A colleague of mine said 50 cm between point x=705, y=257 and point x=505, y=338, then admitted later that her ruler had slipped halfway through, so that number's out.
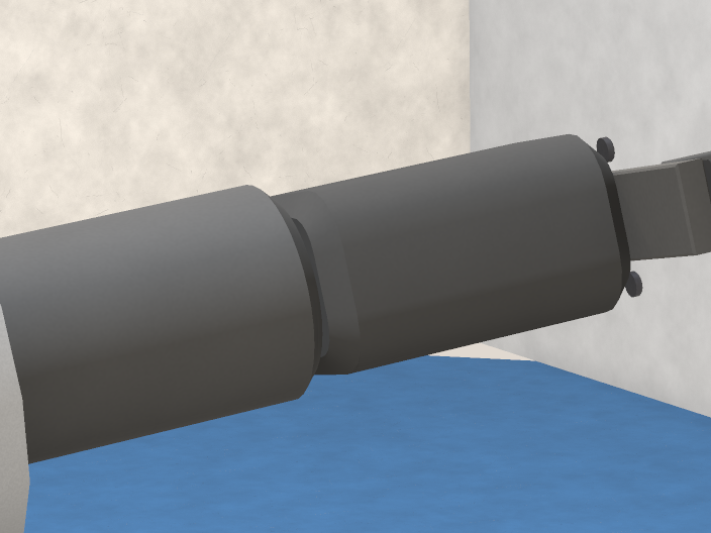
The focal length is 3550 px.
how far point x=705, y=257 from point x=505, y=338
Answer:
Around 53 cm.
